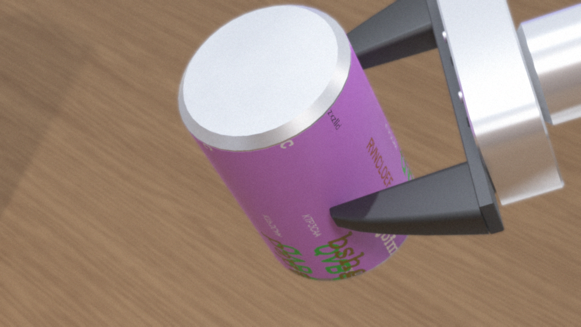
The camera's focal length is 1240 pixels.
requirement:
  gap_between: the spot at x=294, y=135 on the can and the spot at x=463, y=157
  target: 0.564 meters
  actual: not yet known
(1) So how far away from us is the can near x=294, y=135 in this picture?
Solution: 0.474 meters
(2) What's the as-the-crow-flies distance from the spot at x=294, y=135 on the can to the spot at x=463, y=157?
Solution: 2.365 meters
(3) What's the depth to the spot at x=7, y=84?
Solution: 2.993 meters
